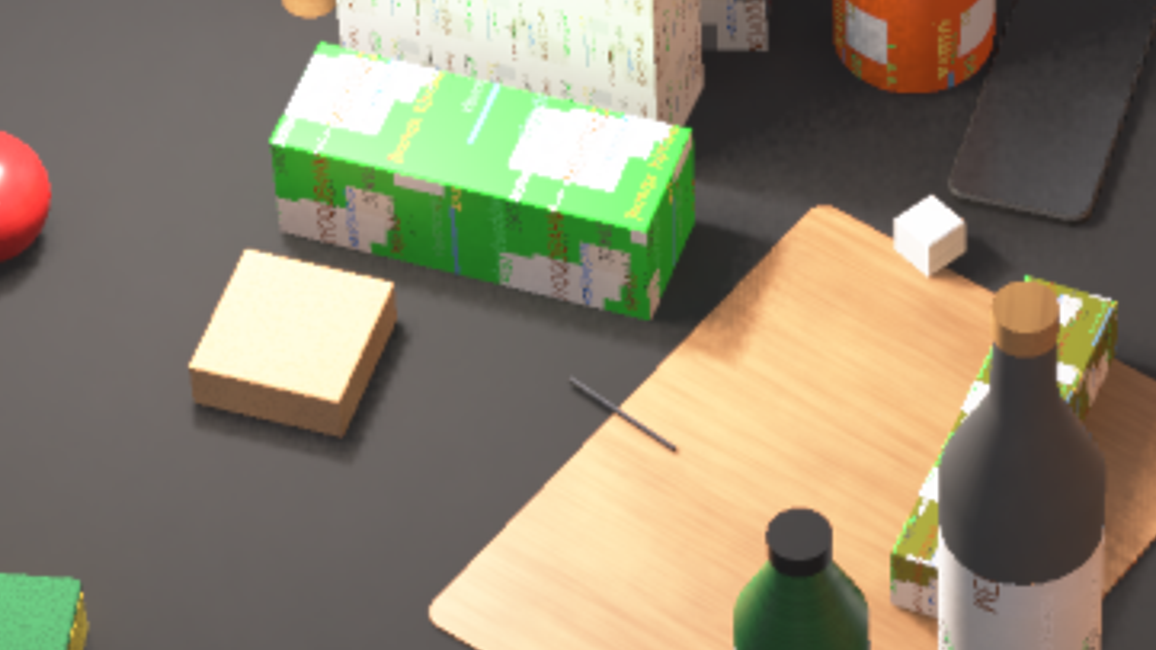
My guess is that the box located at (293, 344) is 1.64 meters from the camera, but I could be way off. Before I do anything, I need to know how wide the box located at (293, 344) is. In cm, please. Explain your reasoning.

Depth ~ 315.7 cm
Opposite edges: (213, 324), (375, 362)
Apparent size = sqrt((375 - 213)**2 + (362 - 324)**2) = 166 px
Focal length ~ 6380 px
Physical size = depth * apparent size / focal length = 315.7 * 166 / 6380 = 8.2 cm
